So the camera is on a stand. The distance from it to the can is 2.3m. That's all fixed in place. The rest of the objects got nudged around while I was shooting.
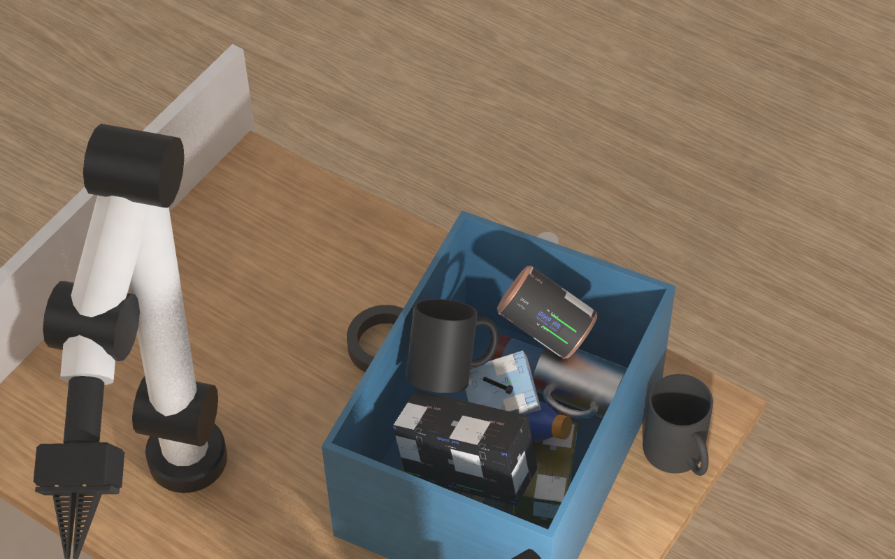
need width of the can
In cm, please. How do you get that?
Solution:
Depth: about 230.0 cm (your figure)
Edge pixels: (531, 335), (563, 289)
Span in the image = sqrt((563 - 531)^2 + (335 - 289)^2) = 56 px
Focal length: about 1800 px
Physical span = depth * span in the image / focal length = 230.0 * 56 / 1800 = 7.2 cm
